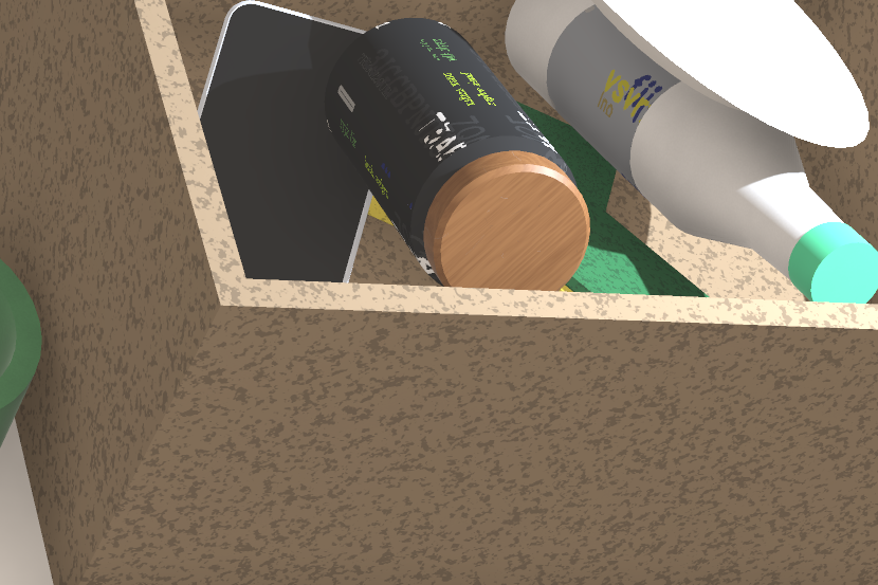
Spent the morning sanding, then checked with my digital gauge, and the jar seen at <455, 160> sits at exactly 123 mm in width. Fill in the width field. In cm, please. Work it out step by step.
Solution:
Physical size = 12.3 cm (your figure)
Answer: 12.3 cm
